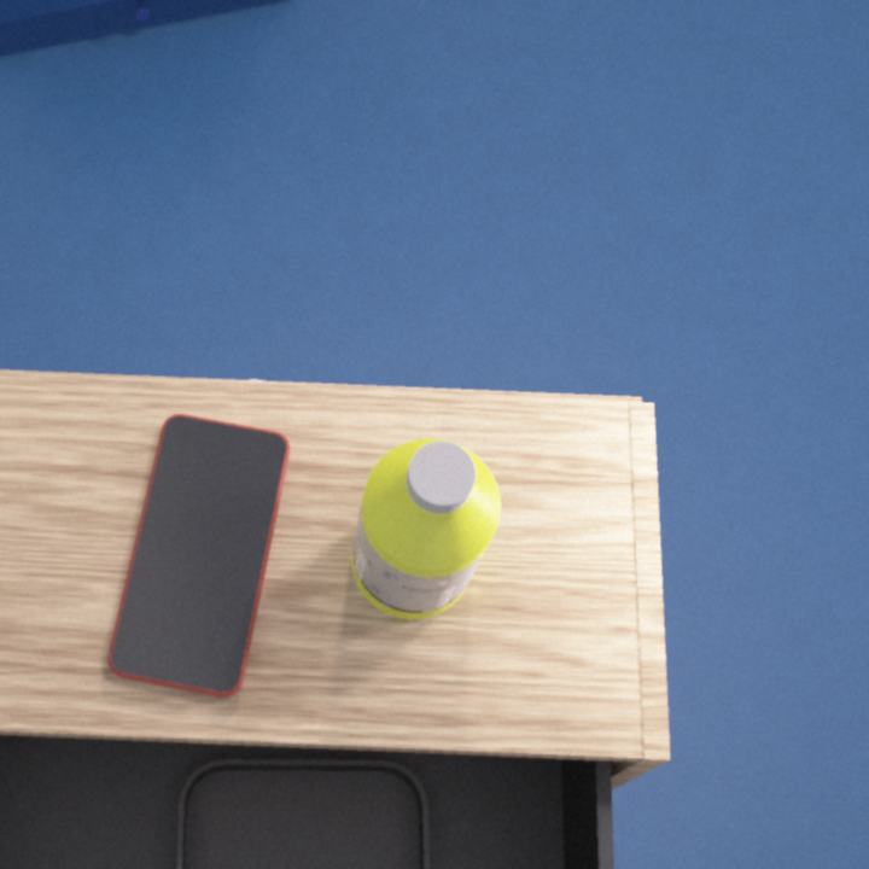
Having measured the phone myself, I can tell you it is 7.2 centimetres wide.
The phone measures 7.2 centimetres across.
